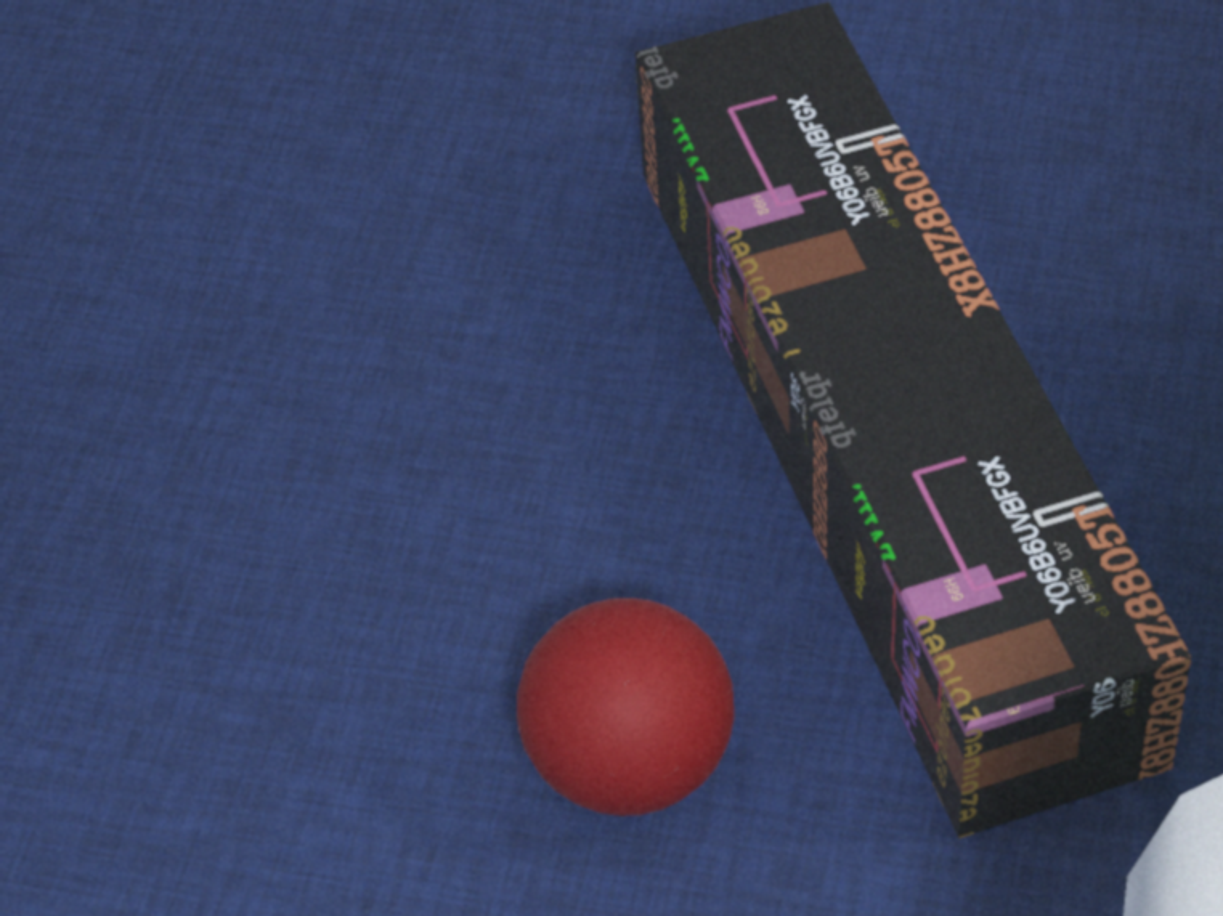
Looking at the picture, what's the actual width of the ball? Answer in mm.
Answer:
39 mm
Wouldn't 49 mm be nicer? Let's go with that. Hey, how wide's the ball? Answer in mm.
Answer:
39 mm
